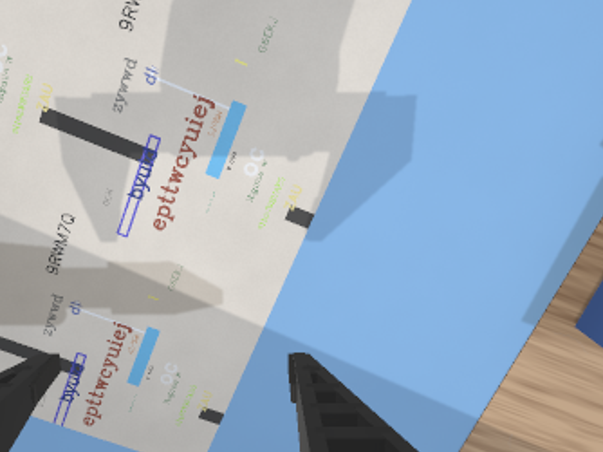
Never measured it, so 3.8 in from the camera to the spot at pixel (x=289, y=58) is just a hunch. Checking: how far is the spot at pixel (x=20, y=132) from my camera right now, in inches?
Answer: About 5.8 in from the camera.
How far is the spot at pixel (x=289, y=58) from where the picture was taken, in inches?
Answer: It's roughly 5.8 in from the lens.
